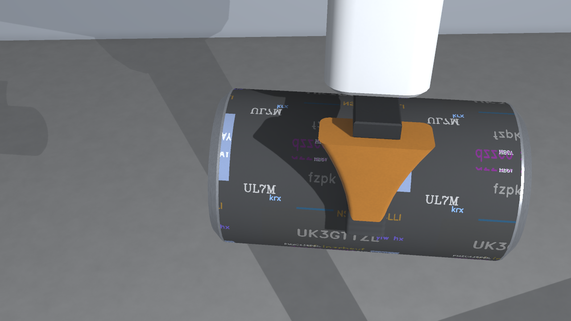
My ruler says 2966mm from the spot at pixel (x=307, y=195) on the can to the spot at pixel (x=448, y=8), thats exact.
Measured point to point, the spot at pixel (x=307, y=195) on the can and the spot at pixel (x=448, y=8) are 2966mm apart.
